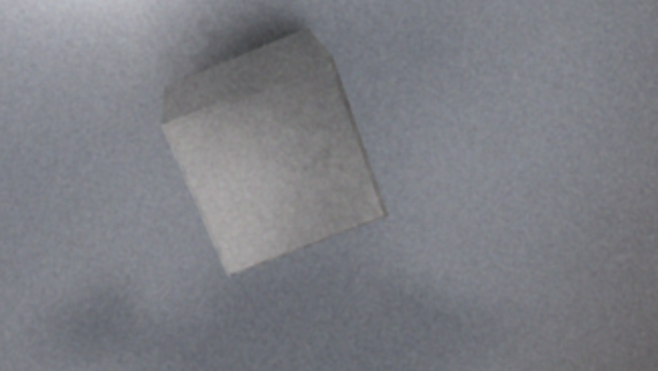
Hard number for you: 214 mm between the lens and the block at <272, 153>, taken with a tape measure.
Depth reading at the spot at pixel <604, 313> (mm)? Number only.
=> 304
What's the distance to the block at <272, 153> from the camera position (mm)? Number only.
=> 214
